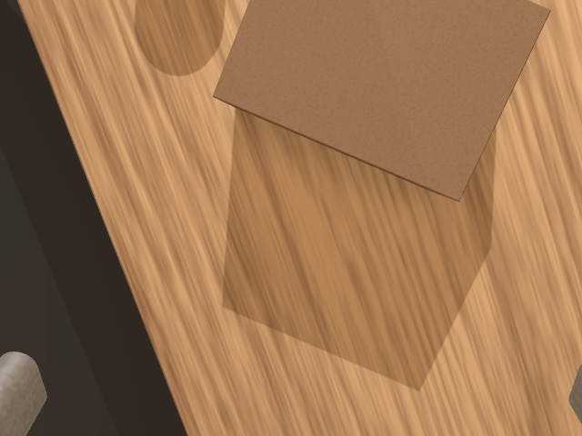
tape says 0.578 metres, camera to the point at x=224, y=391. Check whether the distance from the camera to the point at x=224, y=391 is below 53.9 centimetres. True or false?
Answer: False.
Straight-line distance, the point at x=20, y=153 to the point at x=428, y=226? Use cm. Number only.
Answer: 80.8
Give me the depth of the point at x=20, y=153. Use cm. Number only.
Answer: 97.6
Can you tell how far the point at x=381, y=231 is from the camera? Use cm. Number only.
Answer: 54.3
